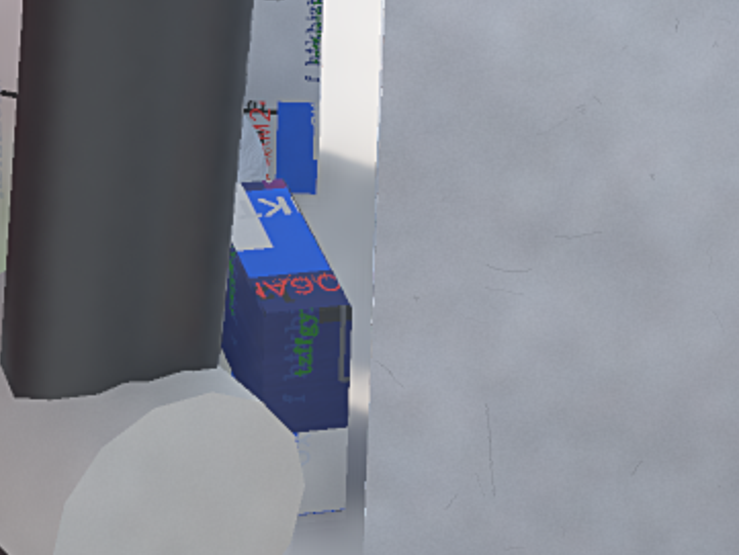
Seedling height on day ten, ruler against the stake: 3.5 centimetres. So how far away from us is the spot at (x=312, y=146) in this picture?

124.3 centimetres.

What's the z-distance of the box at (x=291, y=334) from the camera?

104.4 centimetres.

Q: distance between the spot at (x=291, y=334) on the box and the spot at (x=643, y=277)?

11.2 centimetres.

